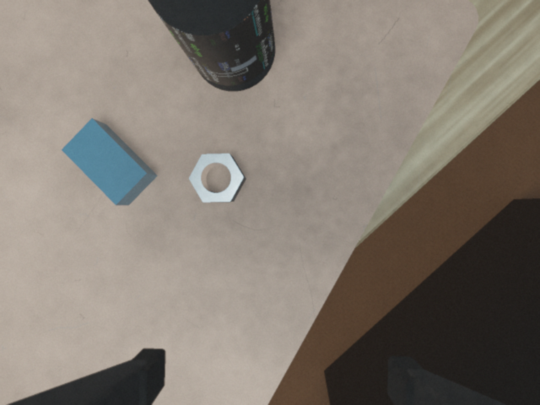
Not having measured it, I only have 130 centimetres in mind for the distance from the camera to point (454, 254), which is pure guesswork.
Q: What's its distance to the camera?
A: 117.8 centimetres
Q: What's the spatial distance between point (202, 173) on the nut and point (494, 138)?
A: 114 centimetres
